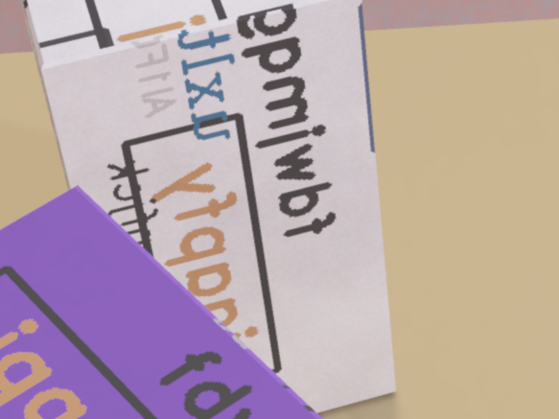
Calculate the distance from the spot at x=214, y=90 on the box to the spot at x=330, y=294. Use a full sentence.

Measured in 3D, the distance from the spot at x=214, y=90 on the box to the spot at x=330, y=294 is 7 centimetres.

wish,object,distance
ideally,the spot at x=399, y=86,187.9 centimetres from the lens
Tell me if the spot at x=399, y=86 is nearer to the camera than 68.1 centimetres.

Yep.

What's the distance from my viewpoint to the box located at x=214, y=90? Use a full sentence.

Relative to the camera, the box located at x=214, y=90 sits at a depth of 37.5 centimetres.

